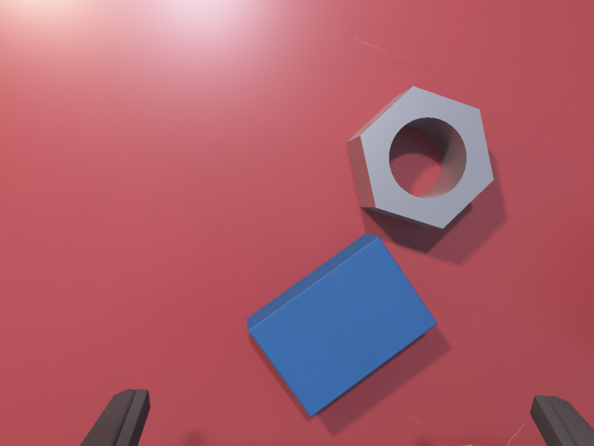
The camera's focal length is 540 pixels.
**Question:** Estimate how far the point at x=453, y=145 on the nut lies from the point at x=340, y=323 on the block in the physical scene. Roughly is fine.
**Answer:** Roughly 7 cm.

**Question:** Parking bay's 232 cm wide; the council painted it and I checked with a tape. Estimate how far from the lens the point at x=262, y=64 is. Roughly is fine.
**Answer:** 18 cm.

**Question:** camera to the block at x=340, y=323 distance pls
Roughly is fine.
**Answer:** About 17 cm.

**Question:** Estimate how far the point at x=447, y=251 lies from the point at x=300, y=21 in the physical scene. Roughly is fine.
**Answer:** Just about 9 cm.

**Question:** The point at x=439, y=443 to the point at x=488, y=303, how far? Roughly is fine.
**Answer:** I get 5 cm.

